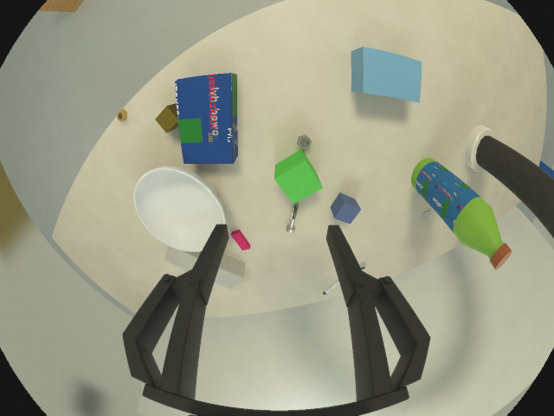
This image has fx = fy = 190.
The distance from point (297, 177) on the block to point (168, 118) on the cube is 175 millimetres.
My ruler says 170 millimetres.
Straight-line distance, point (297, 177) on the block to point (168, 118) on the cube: 170 millimetres.
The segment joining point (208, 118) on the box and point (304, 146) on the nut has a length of 119 millimetres.
